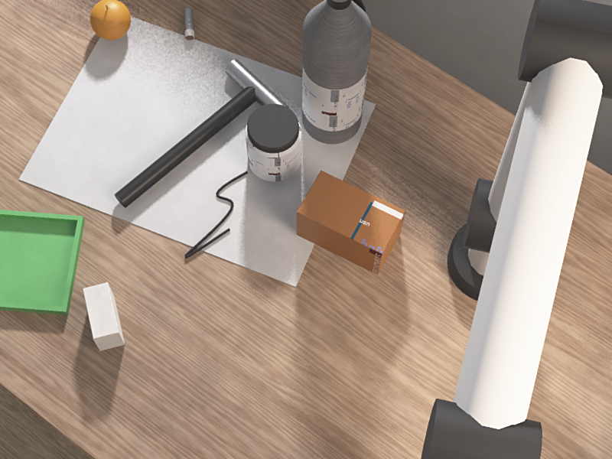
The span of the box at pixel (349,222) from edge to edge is 0.14 m.
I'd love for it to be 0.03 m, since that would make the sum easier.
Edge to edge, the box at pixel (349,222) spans 0.14 m.
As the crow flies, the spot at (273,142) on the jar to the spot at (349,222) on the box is 0.15 m.
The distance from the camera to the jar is 1.44 m.
